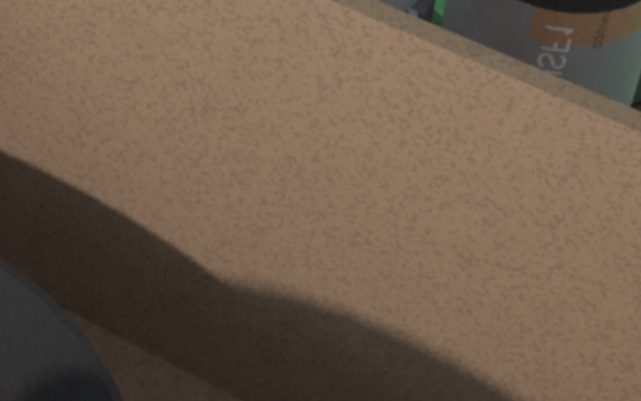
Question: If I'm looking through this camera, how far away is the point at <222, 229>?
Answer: 24.2 inches

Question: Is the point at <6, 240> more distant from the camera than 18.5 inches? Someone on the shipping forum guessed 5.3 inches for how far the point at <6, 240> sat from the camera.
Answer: yes

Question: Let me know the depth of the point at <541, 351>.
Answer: 22.6 inches

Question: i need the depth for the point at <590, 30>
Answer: 24.6 inches

